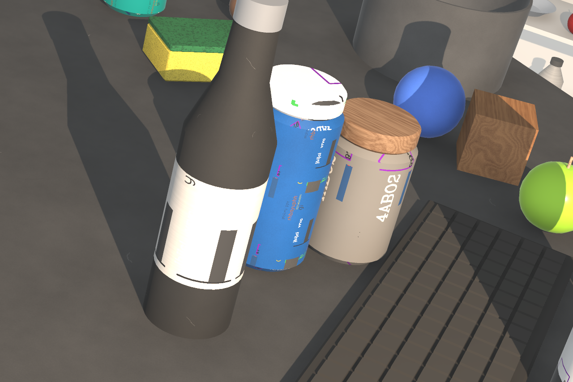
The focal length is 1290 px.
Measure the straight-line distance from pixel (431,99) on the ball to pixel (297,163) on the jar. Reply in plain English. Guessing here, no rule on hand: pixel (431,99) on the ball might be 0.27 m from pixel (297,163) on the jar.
Straight line: 0.308 m.
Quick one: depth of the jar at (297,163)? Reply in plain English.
0.89 m from the camera.
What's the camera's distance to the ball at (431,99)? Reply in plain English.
Roughly 1.164 m from the viewpoint.
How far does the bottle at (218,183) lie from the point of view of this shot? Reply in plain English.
Roughly 0.789 m from the viewpoint.
